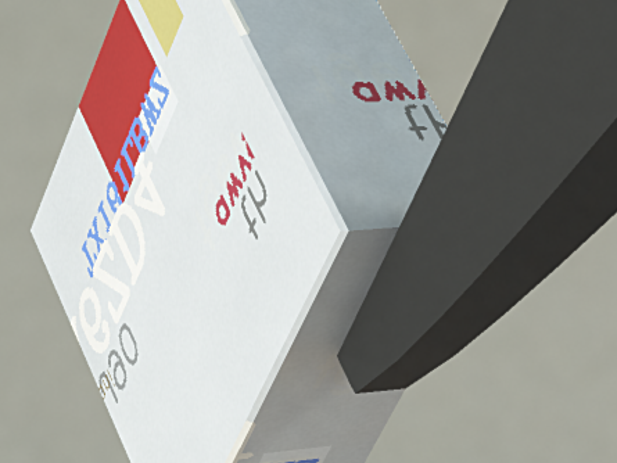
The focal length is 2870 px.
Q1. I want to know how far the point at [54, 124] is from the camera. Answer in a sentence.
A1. The distance from the camera to the point at [54, 124] is 1.659 metres.

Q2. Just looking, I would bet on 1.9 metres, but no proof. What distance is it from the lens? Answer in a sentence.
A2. Along the camera's viewing axis, the point at [54, 124] is 1.659 metres out.

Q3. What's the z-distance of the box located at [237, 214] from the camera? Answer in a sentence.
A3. The range from the camera to the box located at [237, 214] is 0.451 metres.

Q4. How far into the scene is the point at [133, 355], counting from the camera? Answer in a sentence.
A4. The range from the camera to the point at [133, 355] is 0.487 metres.

